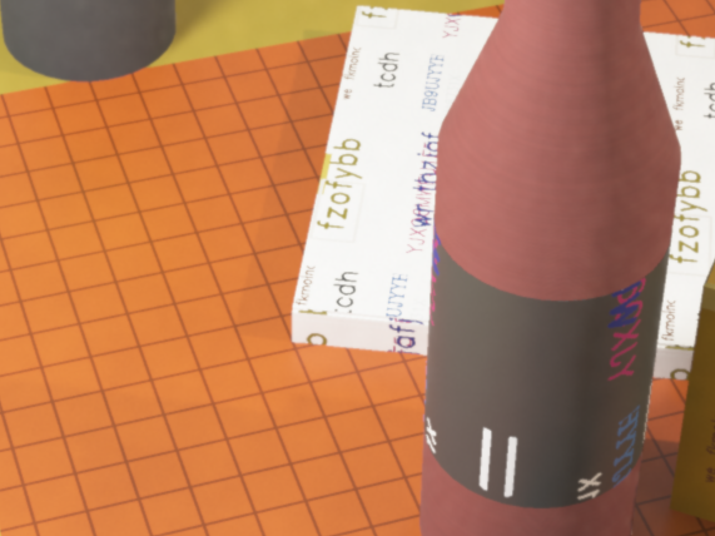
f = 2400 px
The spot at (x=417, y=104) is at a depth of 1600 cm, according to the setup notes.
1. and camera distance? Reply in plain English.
Roughly 79.3 cm. The 1600 cm figure must have the wrong number or unit.
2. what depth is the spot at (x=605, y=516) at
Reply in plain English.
The spot at (x=605, y=516) sits about 64 cm away.
